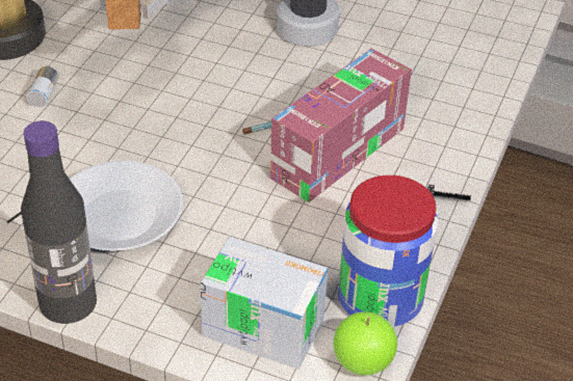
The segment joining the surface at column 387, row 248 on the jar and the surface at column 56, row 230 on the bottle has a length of 30.7 cm.
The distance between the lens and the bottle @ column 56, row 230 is 106.3 cm.
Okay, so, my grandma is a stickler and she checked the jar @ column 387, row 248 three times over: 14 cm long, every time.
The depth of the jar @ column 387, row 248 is 108.7 cm.
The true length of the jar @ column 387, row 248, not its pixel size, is 14 cm.
